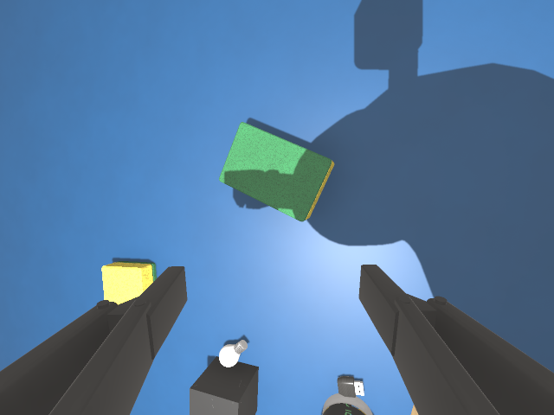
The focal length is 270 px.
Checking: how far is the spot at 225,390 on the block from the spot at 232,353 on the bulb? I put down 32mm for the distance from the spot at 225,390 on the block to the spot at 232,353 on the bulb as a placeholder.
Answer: My estimate is 37mm.
